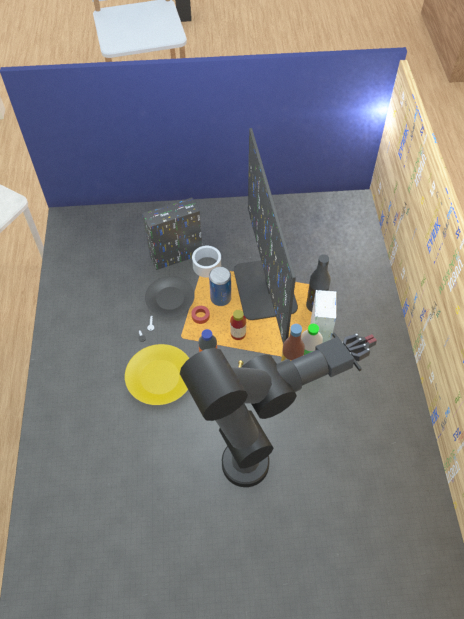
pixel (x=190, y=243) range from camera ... 2.03m
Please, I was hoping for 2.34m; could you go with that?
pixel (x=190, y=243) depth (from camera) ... 2.03m
